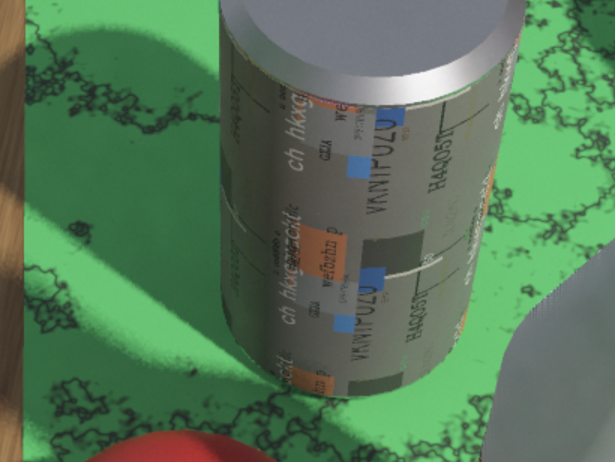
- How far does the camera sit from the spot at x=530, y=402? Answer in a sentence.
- Measured from the camera, the spot at x=530, y=402 is 0.279 metres away.
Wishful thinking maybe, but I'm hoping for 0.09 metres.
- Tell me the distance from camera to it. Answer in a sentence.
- Measured from the camera, the spot at x=530, y=402 is 0.279 metres away.
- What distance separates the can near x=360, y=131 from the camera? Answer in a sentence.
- The range from the camera to the can near x=360, y=131 is 0.361 metres.
